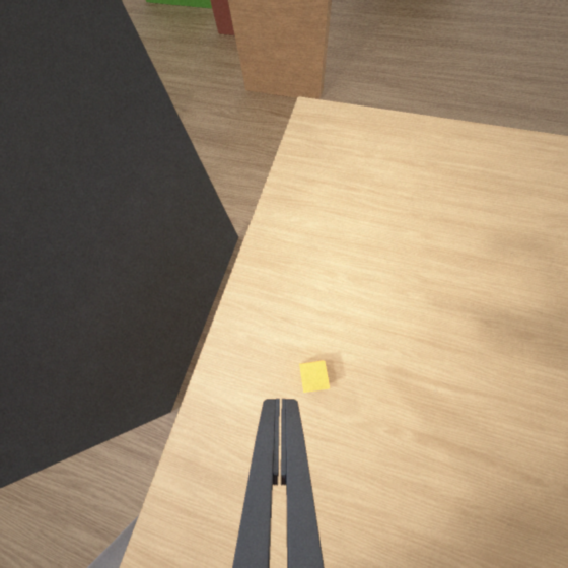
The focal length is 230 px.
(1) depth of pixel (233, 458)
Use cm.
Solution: 29.6 centimetres
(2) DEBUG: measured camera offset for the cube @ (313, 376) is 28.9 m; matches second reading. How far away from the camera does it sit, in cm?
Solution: About 28.9 centimetres, going by the photo. Is 28.9 m a typo?
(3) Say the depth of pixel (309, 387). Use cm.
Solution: 28.6 centimetres
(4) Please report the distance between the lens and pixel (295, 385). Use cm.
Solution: 31.8 centimetres
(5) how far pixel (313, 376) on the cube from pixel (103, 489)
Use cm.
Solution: 127.9 centimetres
